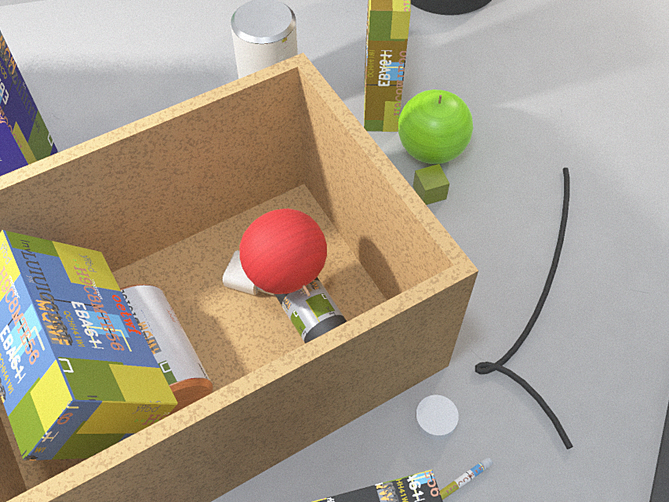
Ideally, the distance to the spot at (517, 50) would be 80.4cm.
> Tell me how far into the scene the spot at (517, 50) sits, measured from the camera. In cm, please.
90.9cm.
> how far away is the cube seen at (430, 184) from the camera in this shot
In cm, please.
76.7cm.
